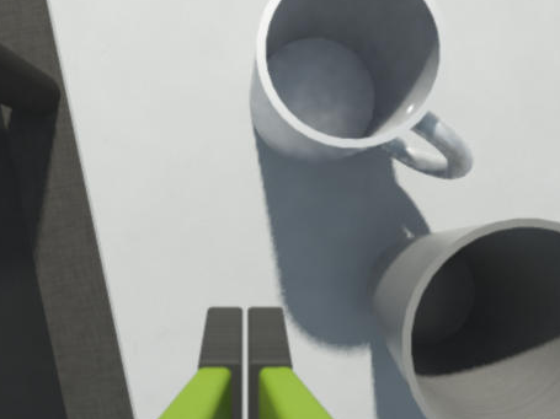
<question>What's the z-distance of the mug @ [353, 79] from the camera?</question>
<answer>~30.9 centimeters.</answer>
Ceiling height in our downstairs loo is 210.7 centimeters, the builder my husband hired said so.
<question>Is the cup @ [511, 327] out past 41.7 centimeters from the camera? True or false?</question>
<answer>False.</answer>
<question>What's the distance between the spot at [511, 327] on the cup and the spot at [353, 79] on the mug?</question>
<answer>~14.4 centimeters.</answer>
